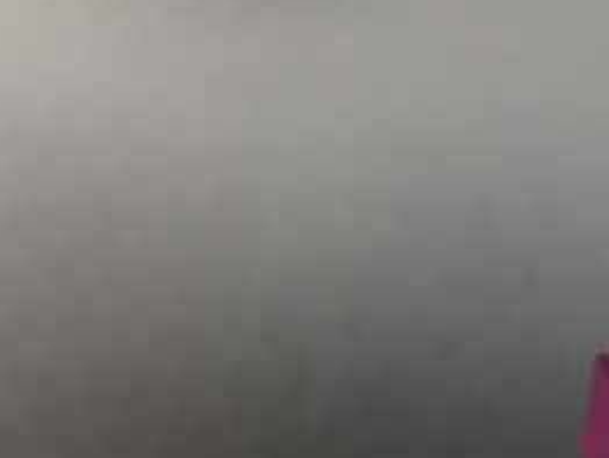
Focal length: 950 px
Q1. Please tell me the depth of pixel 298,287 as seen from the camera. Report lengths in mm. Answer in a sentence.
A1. Seen from the camera, pixel 298,287 lies at a depth of 204 mm.

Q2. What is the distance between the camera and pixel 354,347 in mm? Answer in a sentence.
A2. The scene depth at pixel 354,347 is 213 mm.

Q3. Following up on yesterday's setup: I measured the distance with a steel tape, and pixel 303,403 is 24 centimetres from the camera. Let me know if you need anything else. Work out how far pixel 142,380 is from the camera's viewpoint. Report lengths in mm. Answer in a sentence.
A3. The range from the camera to pixel 142,380 is 232 mm.

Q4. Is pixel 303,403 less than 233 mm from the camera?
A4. No.

